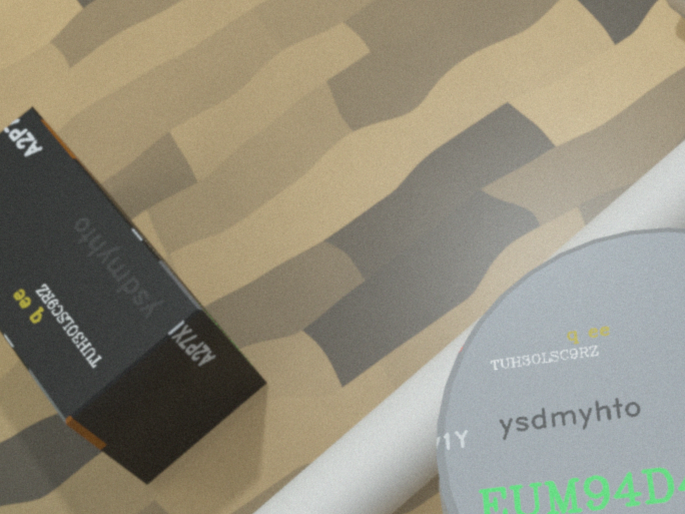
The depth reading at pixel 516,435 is 24.6cm.
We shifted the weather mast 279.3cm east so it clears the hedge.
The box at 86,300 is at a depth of 38cm.
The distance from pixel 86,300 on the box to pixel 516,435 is 16.9cm.
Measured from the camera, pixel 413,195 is 43.1cm away.
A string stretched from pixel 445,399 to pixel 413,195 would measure 18.2cm.
